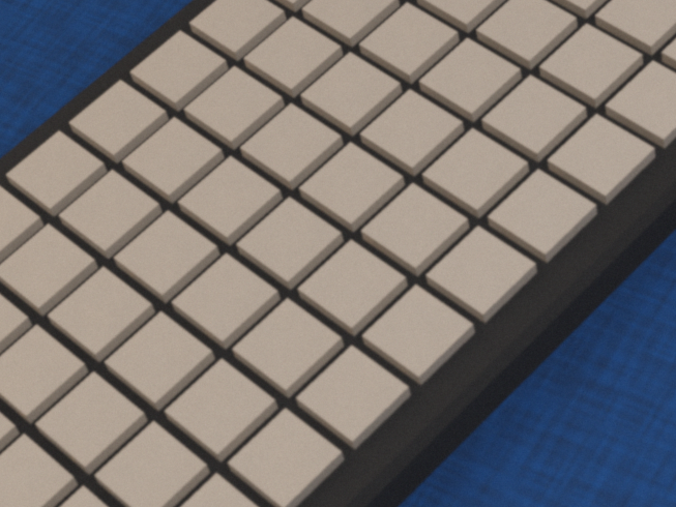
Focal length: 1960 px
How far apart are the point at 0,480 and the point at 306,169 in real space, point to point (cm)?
9.5 centimeters
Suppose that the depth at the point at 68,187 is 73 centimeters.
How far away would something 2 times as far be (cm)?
146 centimeters
